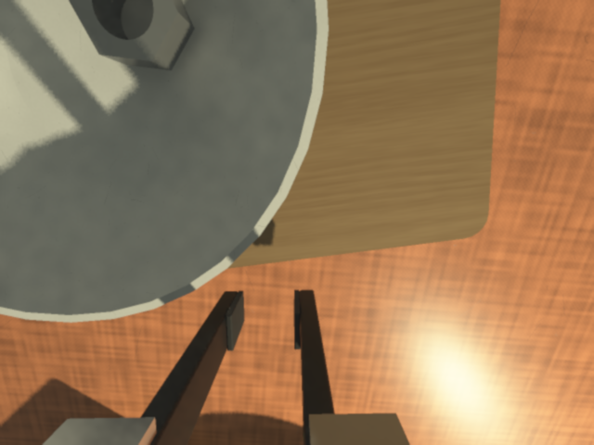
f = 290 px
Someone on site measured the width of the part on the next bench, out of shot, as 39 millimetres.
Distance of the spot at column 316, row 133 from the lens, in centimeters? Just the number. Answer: 13.2
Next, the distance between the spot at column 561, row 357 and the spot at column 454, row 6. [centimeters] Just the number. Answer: 19.3
